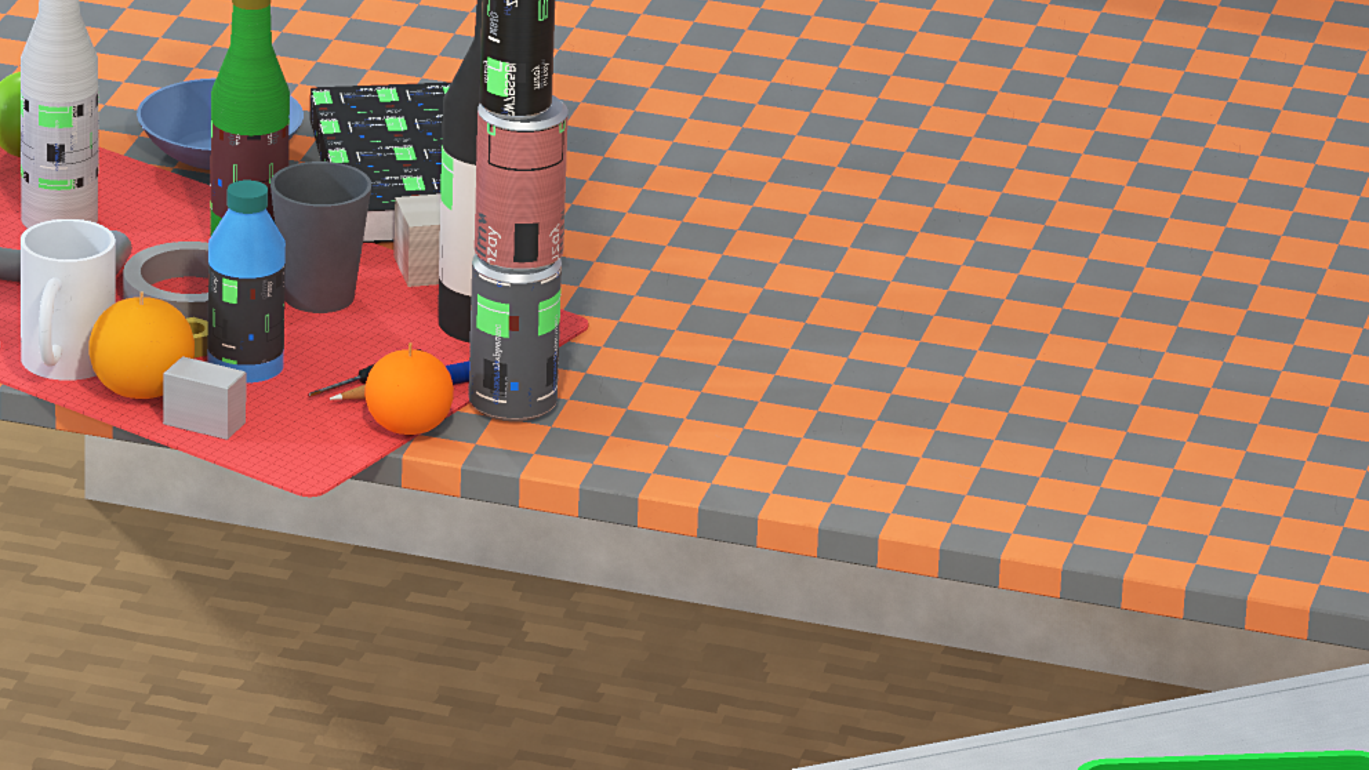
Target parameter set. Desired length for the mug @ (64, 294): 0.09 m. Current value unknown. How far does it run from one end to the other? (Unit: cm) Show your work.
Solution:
Depth ≈ 537.3 cm
Opposite edges: (67, 220), (67, 380)
Span in pixels = 380 − 220 = 160 px
Focal length ≈ 7180 px
Physical span = depth × span in pixels ÷ focal length = 537.3 × 160 ÷ 7180 = 12.0 cm
